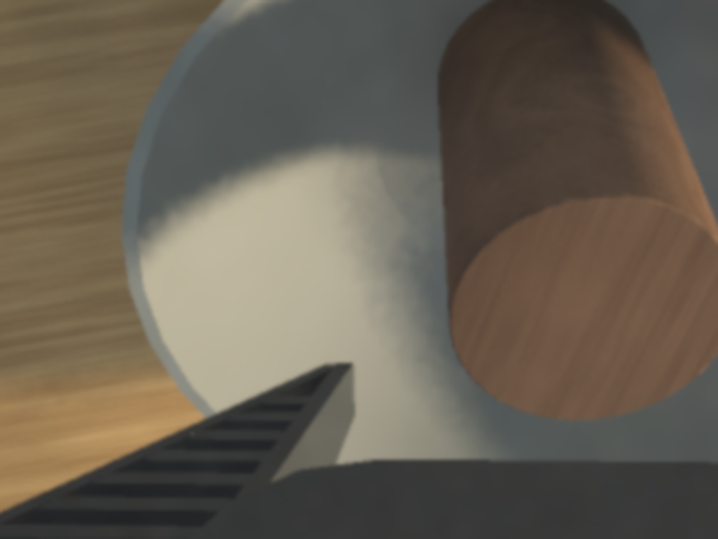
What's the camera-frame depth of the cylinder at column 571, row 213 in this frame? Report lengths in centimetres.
~18.3 cm
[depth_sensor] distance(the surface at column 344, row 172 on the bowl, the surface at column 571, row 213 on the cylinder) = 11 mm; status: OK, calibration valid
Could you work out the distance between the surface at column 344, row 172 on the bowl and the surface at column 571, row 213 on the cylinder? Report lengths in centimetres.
That 11 mm doesn't fit this picture. I'd estimate 11.1 cm.
